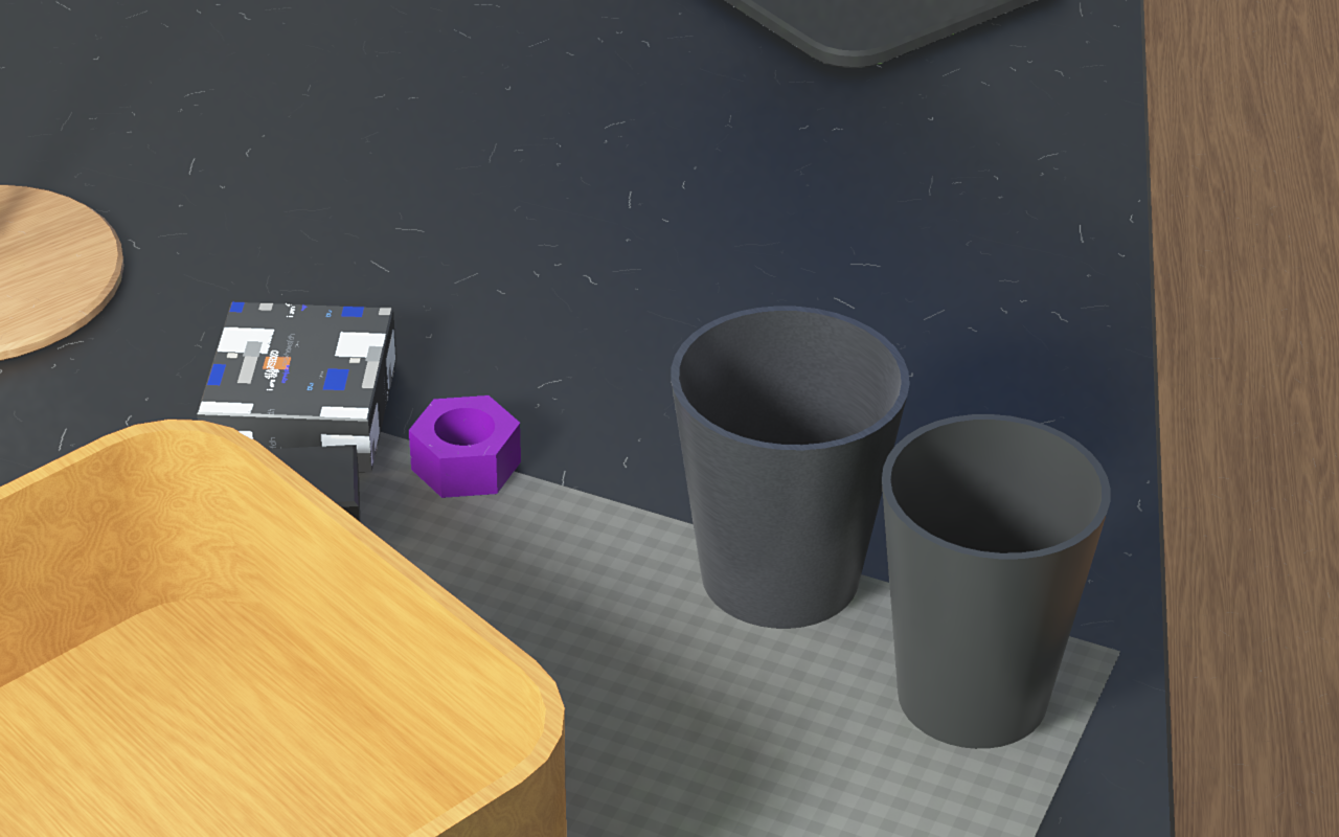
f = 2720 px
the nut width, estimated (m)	0.044
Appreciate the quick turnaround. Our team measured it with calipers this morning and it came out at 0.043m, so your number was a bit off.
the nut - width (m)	0.043
